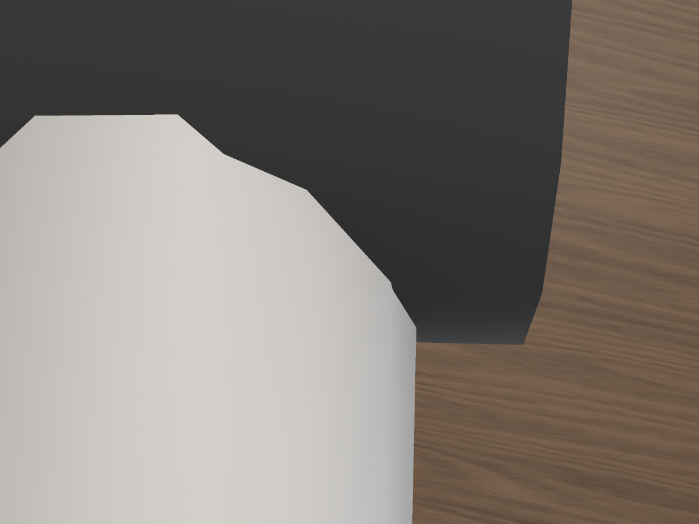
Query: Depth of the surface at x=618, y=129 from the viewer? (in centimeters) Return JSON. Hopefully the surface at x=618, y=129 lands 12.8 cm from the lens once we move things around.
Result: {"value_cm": 137.8}
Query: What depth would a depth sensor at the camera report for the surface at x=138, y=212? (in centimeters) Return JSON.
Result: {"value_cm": 19.9}
